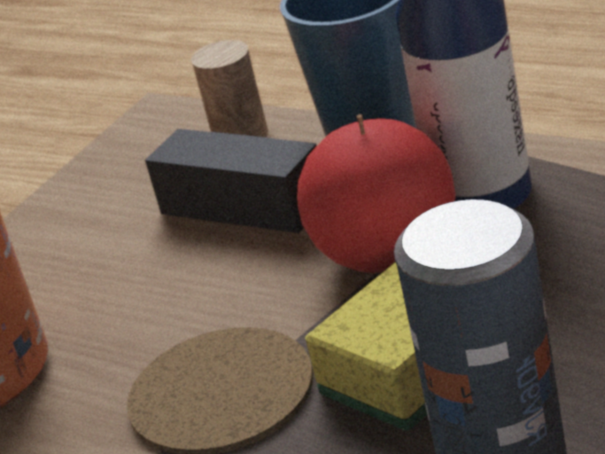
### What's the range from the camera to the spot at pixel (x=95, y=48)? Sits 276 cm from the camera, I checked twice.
276 cm

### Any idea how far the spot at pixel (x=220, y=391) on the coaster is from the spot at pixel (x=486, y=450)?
18 cm

